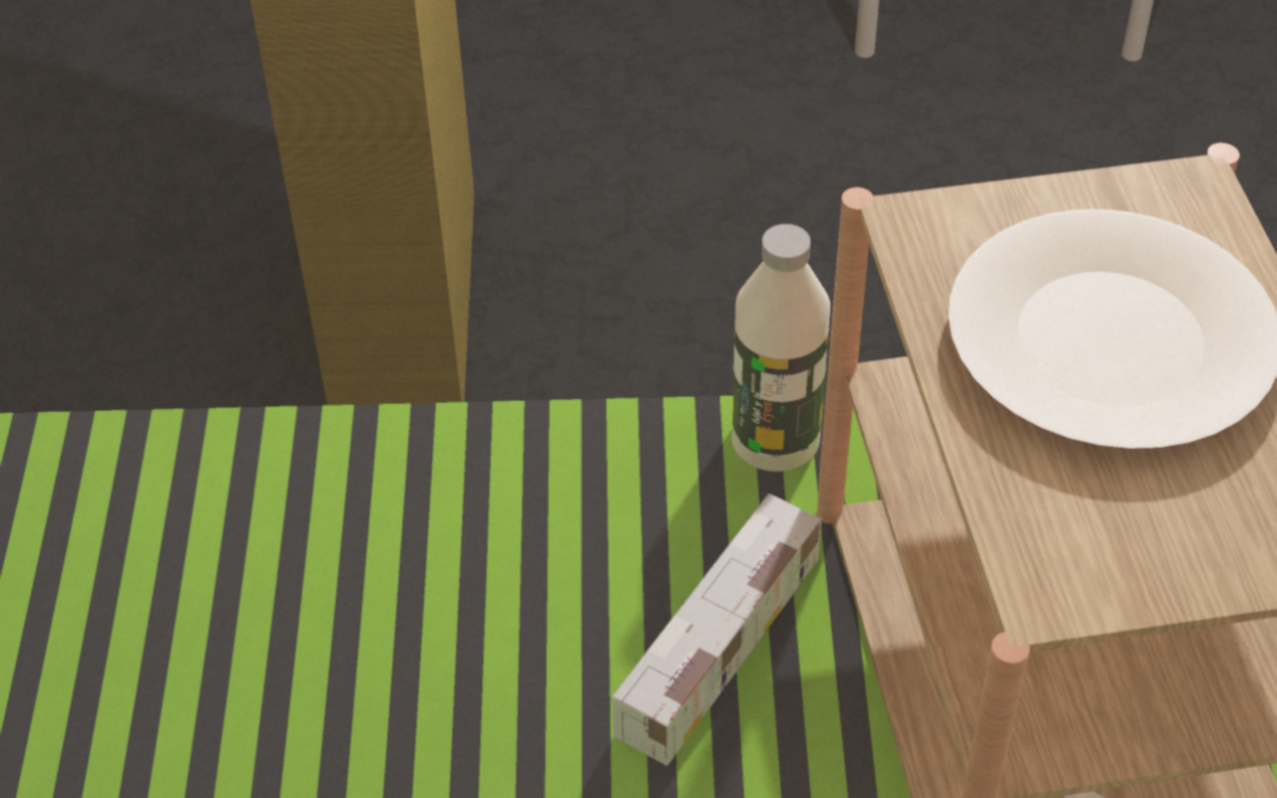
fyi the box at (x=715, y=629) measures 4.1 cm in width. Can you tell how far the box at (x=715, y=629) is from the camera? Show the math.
True size: about 4.1 cm (given)
Opposite edges: (684, 603), (749, 651)
Size in pixels = sqrt((749 - 684)^2 + (651 - 603)^2) = 81 px
Focal length: about 2080 px
Distance = focal length * true size / size in pixels = 2080 * 4.1 / 81 = 105.3 cm
